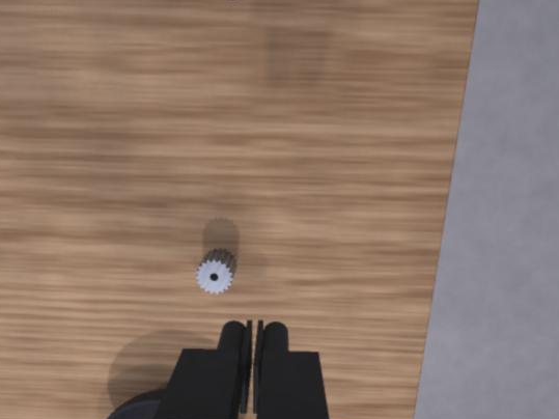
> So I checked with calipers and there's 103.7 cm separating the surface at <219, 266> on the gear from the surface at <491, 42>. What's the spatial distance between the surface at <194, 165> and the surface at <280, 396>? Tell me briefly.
16.8 cm
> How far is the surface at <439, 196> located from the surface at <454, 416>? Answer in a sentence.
I get 134.9 cm.
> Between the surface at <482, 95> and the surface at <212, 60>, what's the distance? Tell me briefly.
Straight line: 98.2 cm.
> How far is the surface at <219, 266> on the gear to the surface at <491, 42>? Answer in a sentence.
It's 103.7 cm, as stated.
